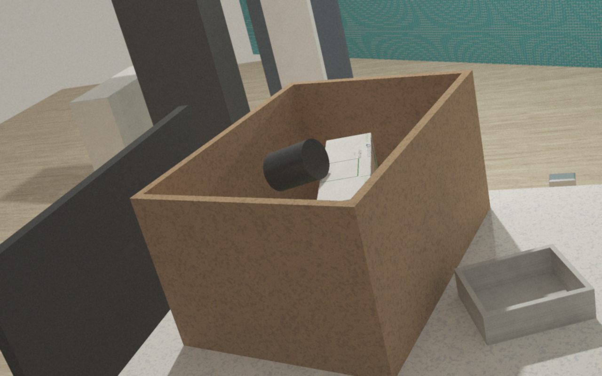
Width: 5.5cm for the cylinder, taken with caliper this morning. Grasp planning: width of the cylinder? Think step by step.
Real size = 5.5 cm (from the question)
Answer: 5.5 cm
